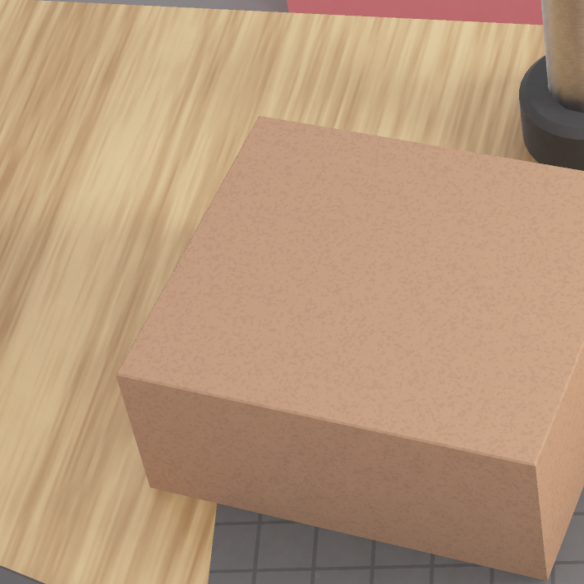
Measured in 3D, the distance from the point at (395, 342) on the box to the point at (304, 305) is 4.8 cm.
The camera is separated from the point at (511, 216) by 105.9 cm.
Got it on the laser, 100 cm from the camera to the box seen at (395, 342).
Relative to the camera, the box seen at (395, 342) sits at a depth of 100 cm.
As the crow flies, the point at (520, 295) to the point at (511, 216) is 4.8 cm.
